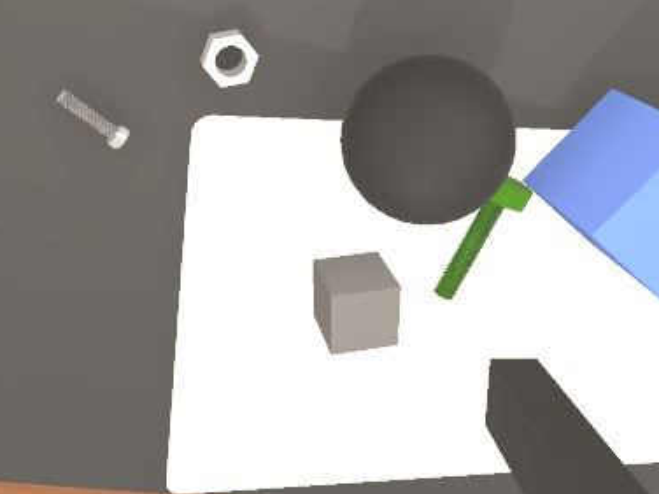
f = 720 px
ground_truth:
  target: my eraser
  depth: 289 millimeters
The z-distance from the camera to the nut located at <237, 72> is 278 millimeters.
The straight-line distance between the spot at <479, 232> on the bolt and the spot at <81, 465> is 228 millimeters.
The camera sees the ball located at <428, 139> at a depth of 251 millimeters.
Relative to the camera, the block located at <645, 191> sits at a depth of 296 millimeters.
